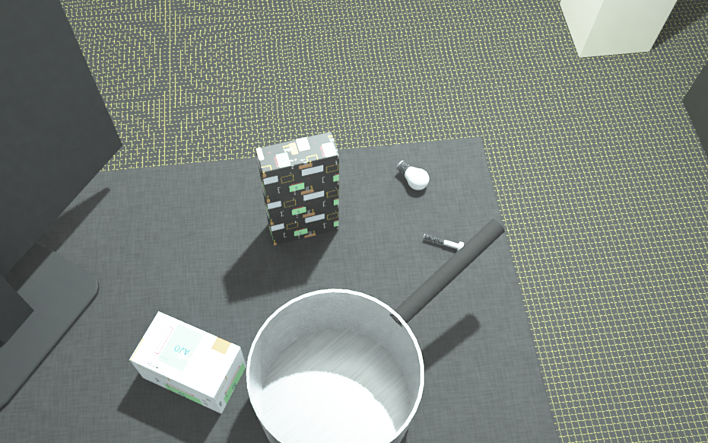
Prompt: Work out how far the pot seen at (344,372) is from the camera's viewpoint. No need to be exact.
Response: The pot seen at (344,372) is at a depth of 36 inches.

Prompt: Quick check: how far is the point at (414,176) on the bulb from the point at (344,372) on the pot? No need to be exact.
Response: Measured in 3D, the distance from the point at (414,176) on the bulb to the point at (344,372) on the pot is 12 inches.

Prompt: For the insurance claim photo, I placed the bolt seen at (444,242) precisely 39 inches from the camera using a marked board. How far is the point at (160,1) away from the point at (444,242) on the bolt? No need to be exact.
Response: Going straight from the point at (444,242) on the bolt to the point at (160,1) covers 68 inches.

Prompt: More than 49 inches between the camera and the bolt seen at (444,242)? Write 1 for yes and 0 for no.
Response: 0

